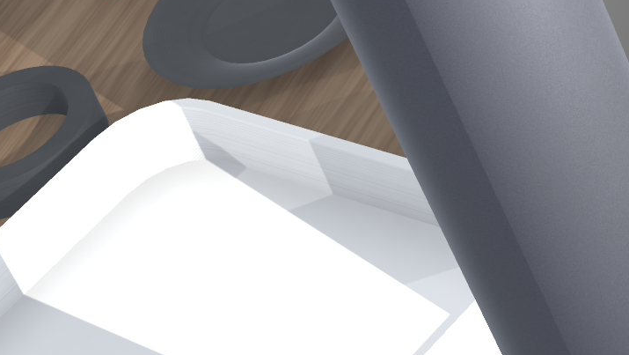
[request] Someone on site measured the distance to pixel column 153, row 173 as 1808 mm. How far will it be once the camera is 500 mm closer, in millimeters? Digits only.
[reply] 1308
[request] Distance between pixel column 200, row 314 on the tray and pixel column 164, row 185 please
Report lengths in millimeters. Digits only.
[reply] 133
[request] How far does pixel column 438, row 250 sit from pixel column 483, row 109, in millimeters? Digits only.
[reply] 597
